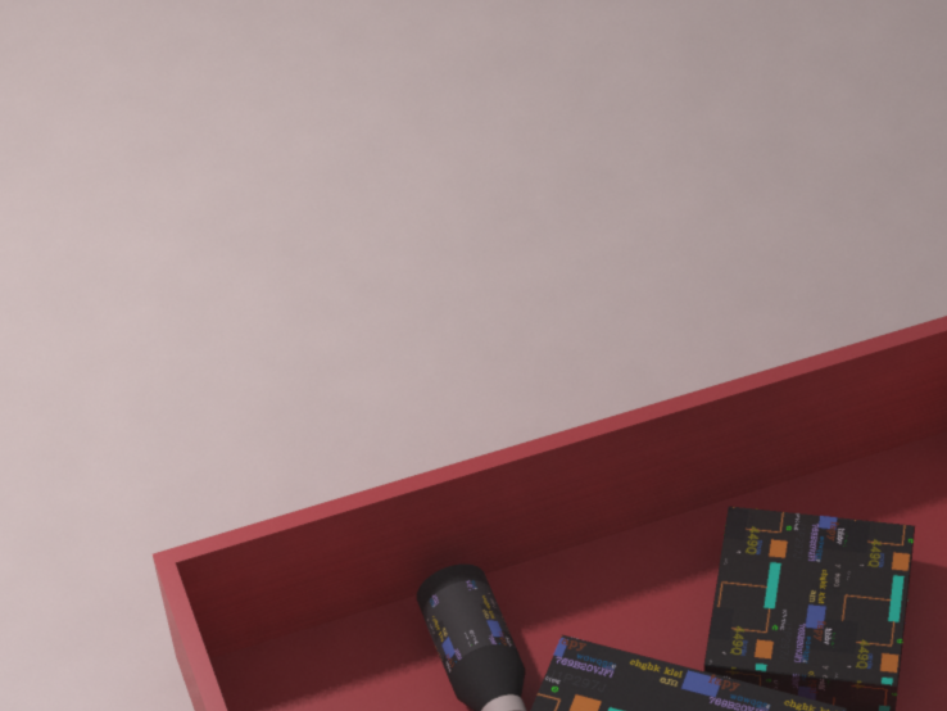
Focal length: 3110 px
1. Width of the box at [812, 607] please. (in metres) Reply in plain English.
0.13 metres
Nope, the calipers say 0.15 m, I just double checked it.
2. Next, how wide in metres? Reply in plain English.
No need to estimate: it's 0.15 metres.
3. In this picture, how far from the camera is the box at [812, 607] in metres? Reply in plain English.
The camera is 2.46 metres from the box at [812, 607].
